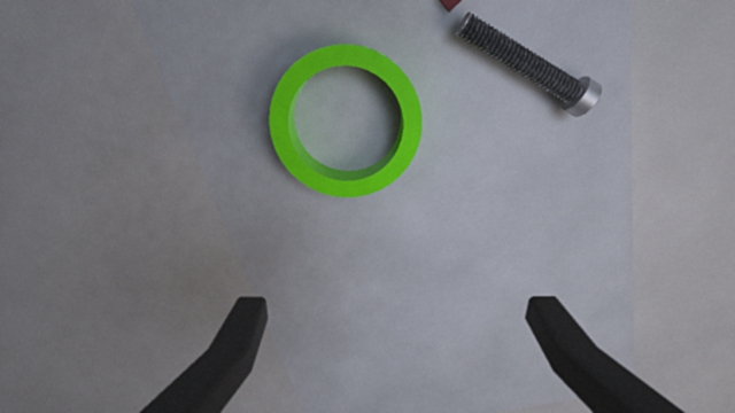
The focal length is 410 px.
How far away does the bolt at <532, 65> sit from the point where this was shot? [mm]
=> Roughly 259 millimetres
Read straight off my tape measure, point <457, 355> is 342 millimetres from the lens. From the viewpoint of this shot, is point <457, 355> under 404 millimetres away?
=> Yes
